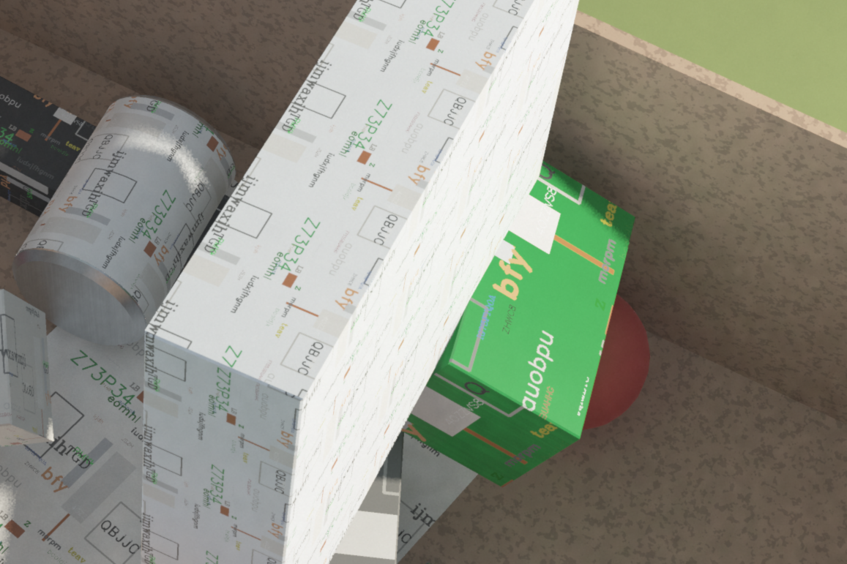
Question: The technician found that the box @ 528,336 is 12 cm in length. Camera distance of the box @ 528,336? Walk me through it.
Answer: Actual size ≈ 12.0 cm (your figure)
Opposite edges: (471, 469), (611, 202)
Apparent size = sqrt((611 - 471)^2 + (469 - 202)^2) = 301 px
Focal length ≈ 2400 px
Distance = focal length * actual size / apparent size = 2400 * 12.0 / 301 = 95.7 cm
